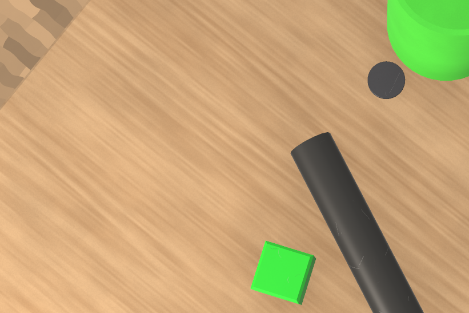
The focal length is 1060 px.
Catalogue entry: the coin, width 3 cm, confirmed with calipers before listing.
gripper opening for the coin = 3 cm
